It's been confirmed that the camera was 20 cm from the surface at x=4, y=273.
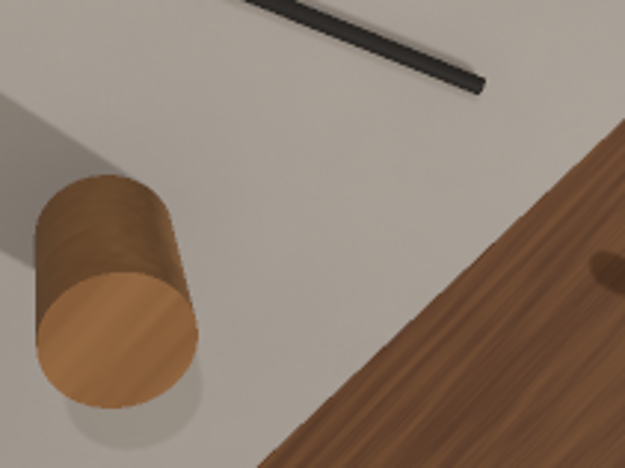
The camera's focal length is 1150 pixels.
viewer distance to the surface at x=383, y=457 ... 24.1 cm
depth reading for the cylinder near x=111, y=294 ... 16.9 cm
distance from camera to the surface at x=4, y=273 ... 20 cm
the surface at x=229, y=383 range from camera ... 22.2 cm
